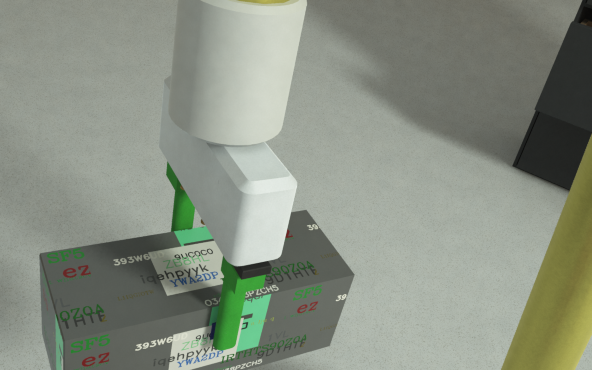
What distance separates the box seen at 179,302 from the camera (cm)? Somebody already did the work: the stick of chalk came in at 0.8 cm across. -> ~37.6 cm
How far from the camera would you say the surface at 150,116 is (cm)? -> ~123.3 cm
